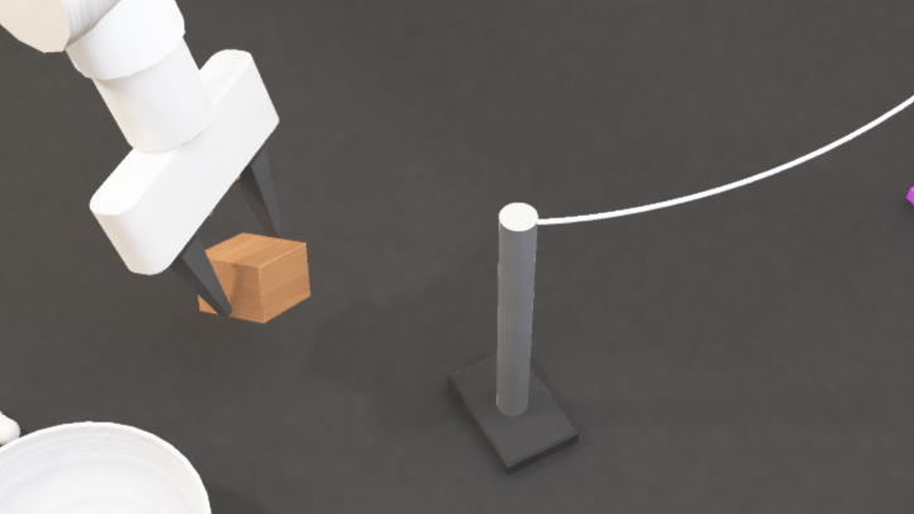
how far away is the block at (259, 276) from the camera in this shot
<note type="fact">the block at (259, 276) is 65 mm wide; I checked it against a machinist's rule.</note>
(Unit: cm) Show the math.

Physical size ≈ 6.5 cm, as given
Opposite edges: (224, 289), (306, 257)
Apparent size = √((306 − 224)² + (289 − 257)²) = 88 px
Focal length ≈ 1160 px
Depth = focal length × physical size ÷ apparent size = 1160 × 6.5 ÷ 88 = 85.7 cm
